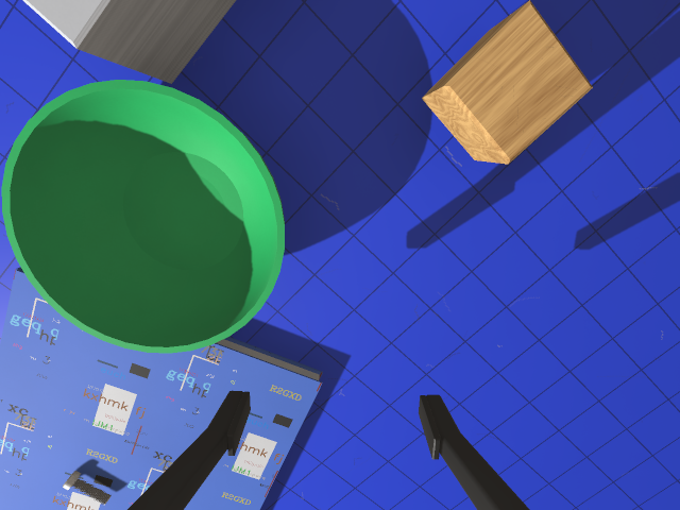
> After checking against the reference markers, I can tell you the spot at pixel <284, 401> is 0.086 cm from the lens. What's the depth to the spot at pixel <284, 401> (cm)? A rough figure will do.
That 0.086 cm doesn't fit this picture. I'd estimate 21 cm.
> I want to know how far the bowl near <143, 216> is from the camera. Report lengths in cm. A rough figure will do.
18 cm
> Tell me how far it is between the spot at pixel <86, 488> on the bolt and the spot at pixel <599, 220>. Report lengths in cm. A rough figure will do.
32 cm
